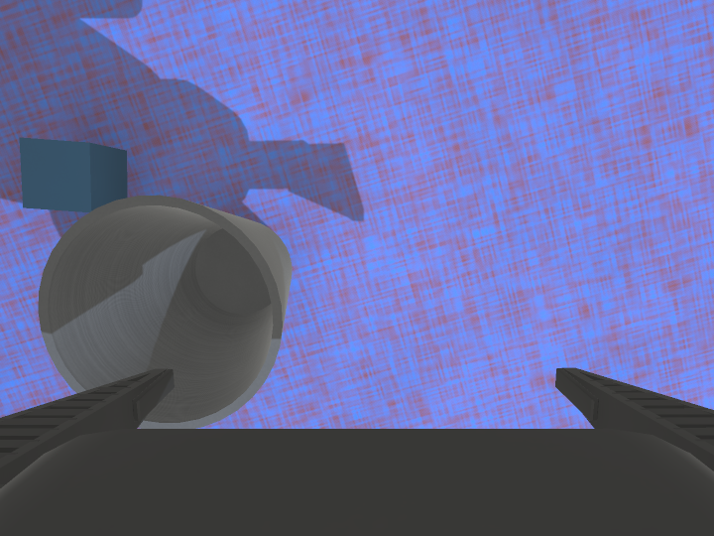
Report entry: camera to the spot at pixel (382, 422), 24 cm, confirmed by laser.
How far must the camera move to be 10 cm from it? 14 cm
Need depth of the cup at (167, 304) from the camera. roughly 19.3 cm
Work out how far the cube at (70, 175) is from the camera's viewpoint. roughly 18.8 cm
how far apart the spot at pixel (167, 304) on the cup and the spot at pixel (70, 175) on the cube roughly 7.1 cm
